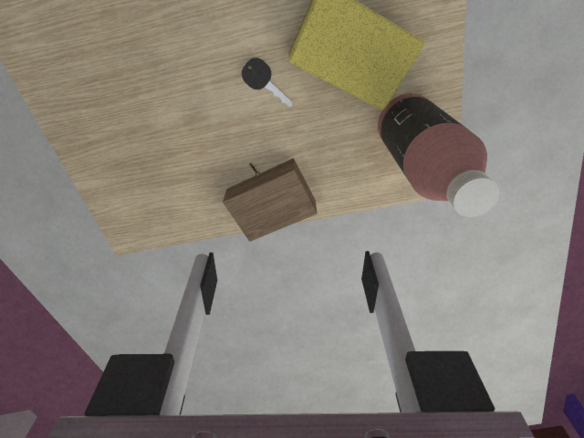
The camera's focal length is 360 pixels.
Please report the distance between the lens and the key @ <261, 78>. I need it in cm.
35.9 cm

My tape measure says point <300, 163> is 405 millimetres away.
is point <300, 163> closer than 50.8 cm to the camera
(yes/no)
yes

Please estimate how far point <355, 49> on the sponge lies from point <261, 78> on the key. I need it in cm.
9.5 cm

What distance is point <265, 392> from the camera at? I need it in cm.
63.6 cm

